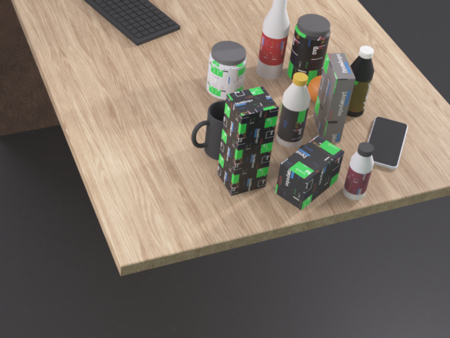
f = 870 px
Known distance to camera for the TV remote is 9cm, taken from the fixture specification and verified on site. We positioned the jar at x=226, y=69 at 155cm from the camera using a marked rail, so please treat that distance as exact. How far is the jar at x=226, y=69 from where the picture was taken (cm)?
155
